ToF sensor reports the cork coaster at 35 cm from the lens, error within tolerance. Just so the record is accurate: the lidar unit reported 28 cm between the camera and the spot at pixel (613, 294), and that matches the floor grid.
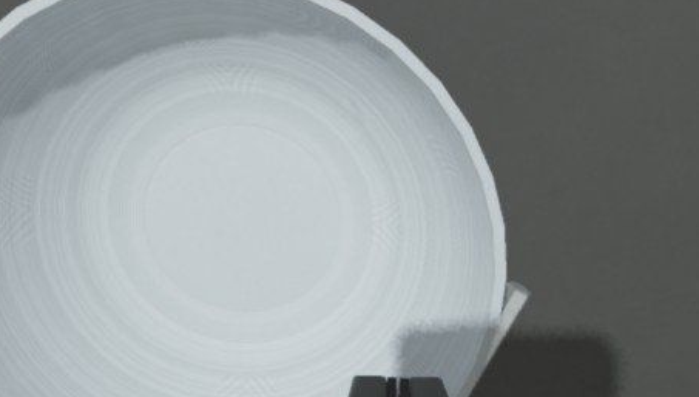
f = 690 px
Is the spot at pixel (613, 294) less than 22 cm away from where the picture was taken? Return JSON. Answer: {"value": false}
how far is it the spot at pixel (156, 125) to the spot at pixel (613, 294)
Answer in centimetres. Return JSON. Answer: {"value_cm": 19}
